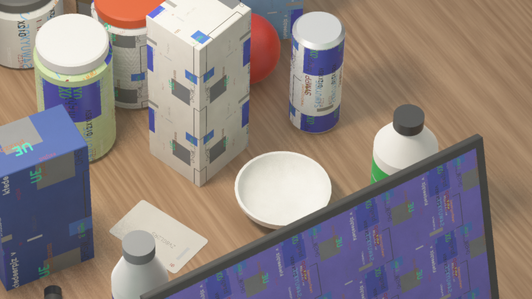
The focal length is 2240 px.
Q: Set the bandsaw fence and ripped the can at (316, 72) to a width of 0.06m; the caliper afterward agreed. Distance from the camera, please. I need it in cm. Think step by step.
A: True size = 6.0 cm (your figure)
Edges: (290, 71), (342, 73)
Apparent size = √((342 - 290)² + (73 - 71)²) = 52 px
Distance from the camera = focal length · true size / apparent size = 2240 · 6.0 / 52 = 258.5 cm
